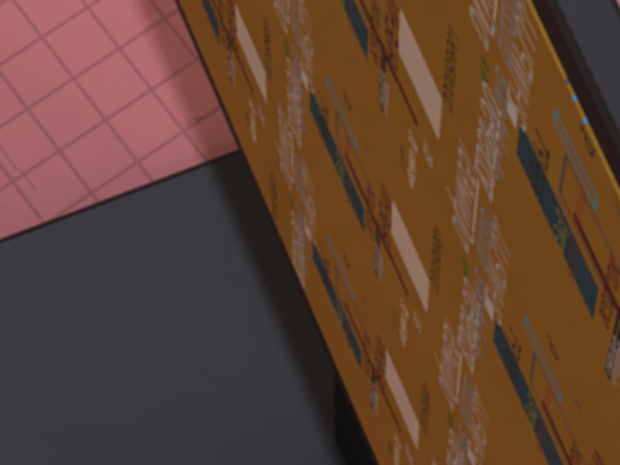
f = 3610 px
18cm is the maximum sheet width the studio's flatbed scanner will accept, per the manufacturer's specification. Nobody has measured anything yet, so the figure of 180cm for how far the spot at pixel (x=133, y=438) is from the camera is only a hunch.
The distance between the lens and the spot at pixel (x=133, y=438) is 91cm.
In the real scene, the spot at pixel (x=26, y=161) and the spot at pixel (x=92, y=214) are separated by 3cm, point to point.
